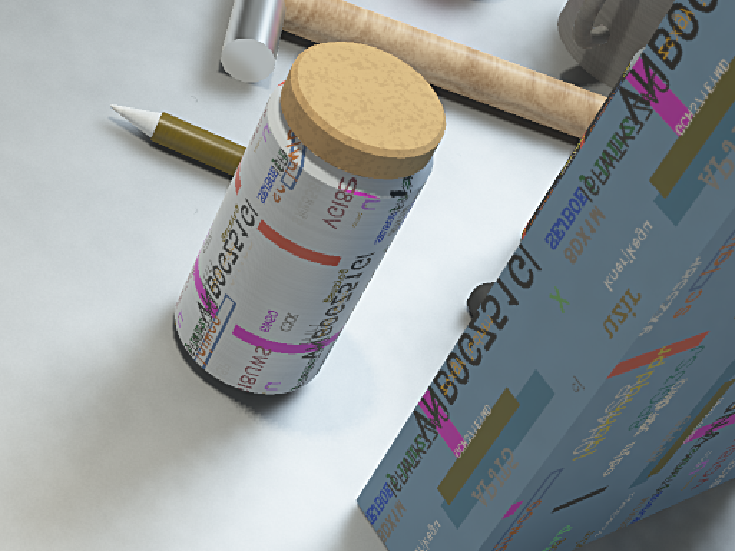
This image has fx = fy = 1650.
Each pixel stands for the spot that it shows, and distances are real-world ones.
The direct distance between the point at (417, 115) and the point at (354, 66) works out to 3 cm.
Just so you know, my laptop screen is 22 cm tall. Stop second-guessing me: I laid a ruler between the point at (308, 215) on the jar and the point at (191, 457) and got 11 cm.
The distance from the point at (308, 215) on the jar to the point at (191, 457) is 11 cm.
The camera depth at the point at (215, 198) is 73.2 cm.
